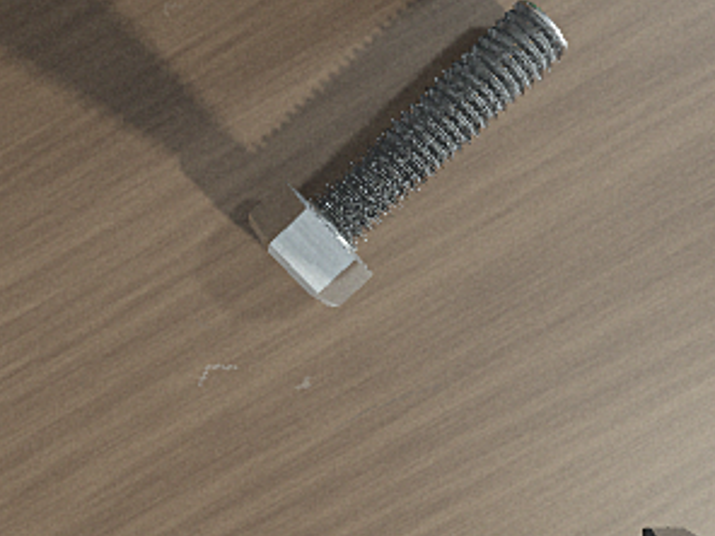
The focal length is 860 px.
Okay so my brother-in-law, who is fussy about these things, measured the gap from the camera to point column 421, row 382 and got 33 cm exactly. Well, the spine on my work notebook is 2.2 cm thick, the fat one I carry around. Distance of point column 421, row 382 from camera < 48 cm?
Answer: Yep
